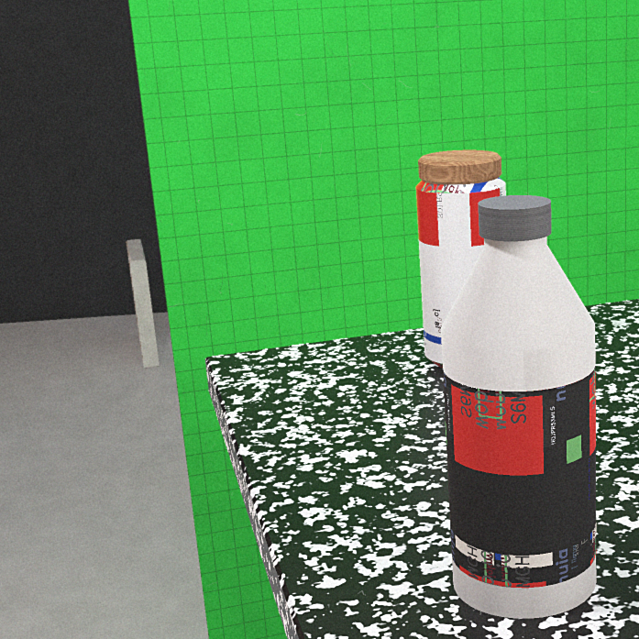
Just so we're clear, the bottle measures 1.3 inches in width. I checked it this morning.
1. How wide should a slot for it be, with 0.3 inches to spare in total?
1.6 inches
